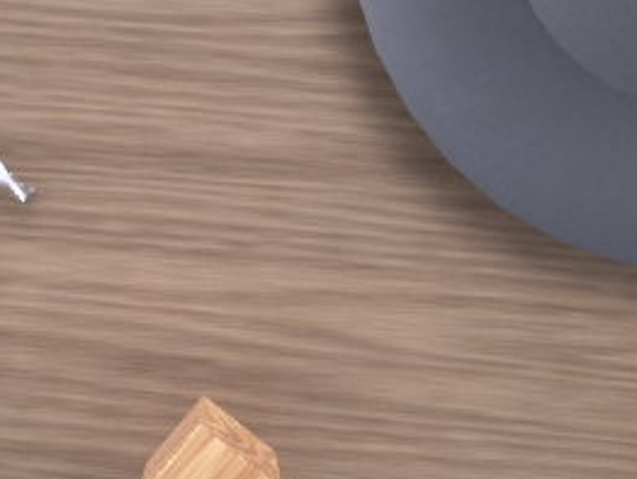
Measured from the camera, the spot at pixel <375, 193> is 0.21 m away.
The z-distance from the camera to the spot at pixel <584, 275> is 0.22 m.
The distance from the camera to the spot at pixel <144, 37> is 0.19 m.
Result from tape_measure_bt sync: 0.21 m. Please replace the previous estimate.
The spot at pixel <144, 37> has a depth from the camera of 0.21 m.
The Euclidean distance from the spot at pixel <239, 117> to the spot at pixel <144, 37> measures 0.04 m.
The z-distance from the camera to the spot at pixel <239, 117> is 0.22 m.
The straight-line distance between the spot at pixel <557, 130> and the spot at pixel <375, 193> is 0.06 m.
